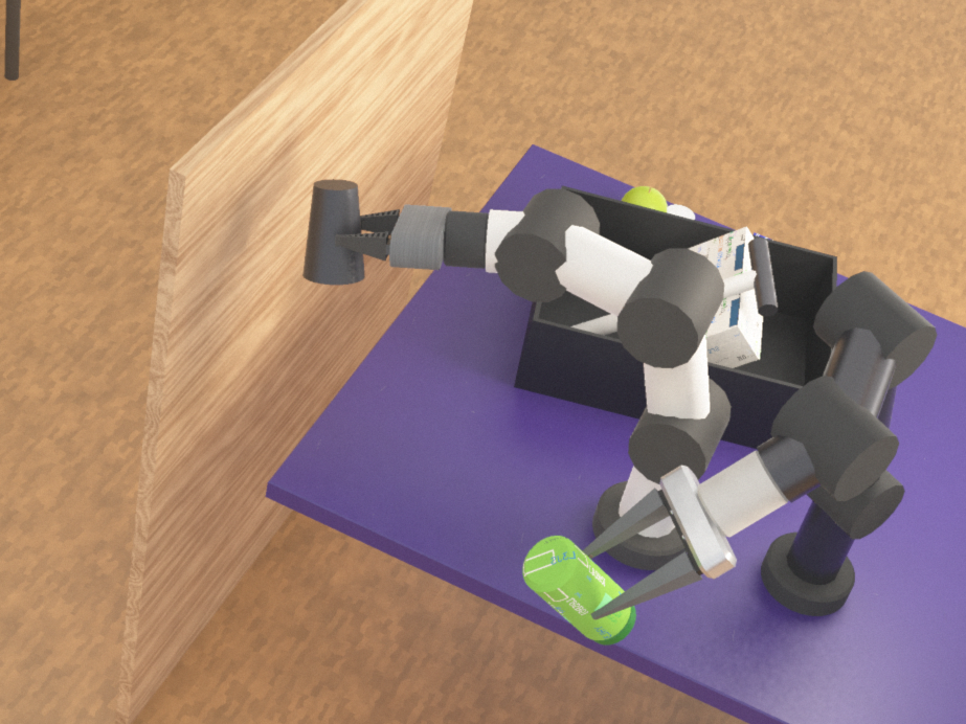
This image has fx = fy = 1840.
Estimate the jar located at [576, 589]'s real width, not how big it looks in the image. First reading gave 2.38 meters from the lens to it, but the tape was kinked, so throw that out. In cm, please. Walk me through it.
Distance ~ 186.2 cm
Edges: (560, 613), (600, 568)
Size in pixels = sqrt((600 - 560)**2 + (613 - 568)**2) = 60 px
True size = distance * size in pixels / focal length = 186.2 * 60 / 1840 = 6.1 cm
